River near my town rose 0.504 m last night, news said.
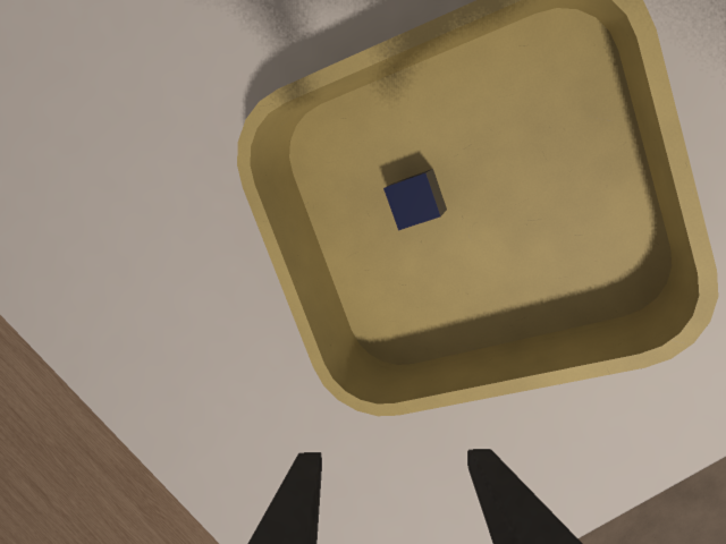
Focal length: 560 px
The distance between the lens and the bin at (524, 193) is 0.309 m.
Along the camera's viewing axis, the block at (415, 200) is 0.301 m out.
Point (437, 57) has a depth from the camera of 0.302 m.
